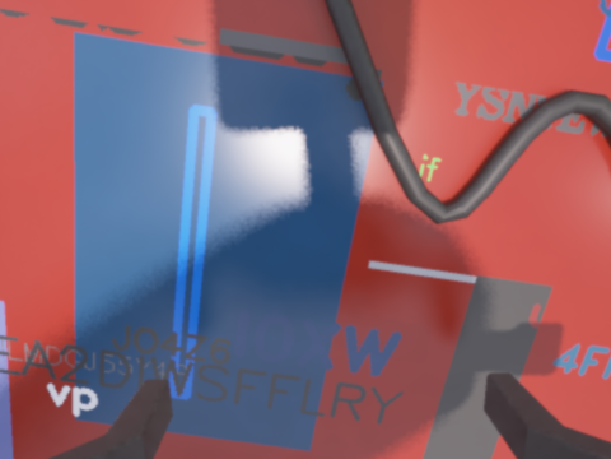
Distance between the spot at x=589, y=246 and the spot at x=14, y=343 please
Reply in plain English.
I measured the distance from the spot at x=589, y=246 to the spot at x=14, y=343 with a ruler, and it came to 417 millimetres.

Straight line: 417 millimetres.

